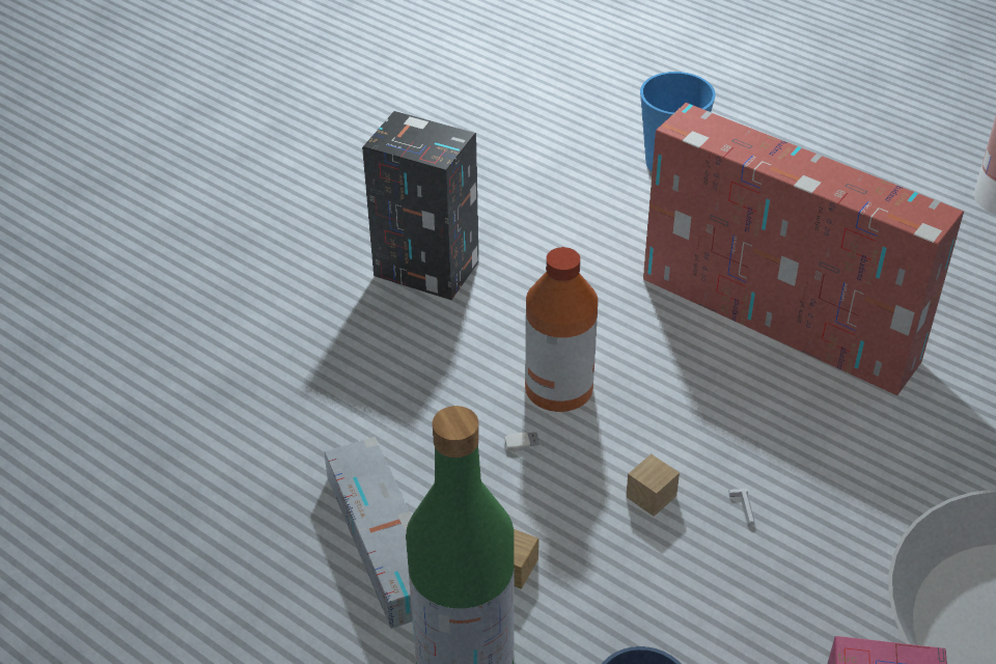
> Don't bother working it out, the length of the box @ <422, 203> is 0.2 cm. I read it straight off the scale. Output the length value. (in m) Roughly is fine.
I think there's been a mix-up: it looks like 0.2 m, not 0.2 cm.
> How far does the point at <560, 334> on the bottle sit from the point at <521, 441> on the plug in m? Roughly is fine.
0.1 m
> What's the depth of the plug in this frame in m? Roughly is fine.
1.3 m
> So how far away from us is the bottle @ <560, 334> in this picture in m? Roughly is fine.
1.3 m
